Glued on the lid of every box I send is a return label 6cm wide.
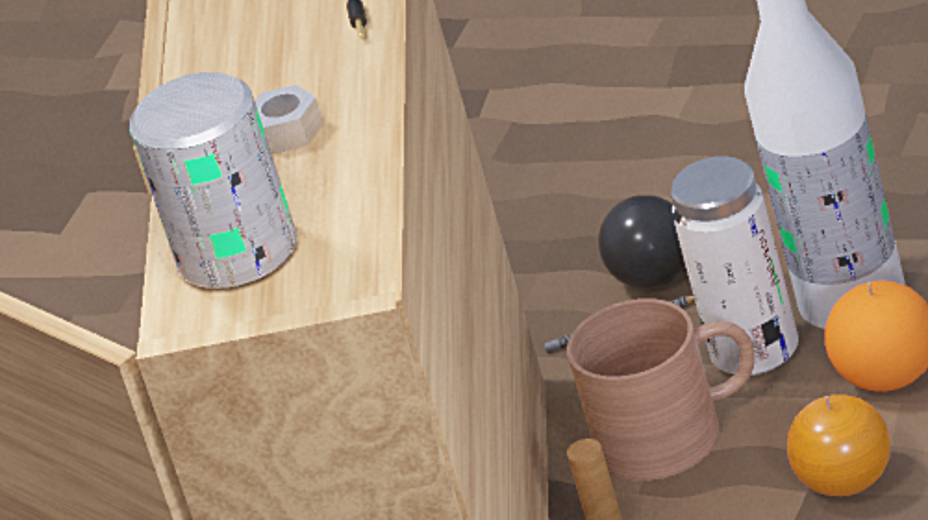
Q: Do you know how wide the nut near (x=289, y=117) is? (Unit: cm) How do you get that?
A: Depth ≈ 292.8 cm
Edge pixels: (263, 124), (319, 110)
Size in pixels = √((319 - 263)² + (124 - 110)²) = 58 px
Focal length ≈ 4820 px
Real size = depth · size in pixels / focal length = 292.8 · 58 / 4820 = 3.5 cm
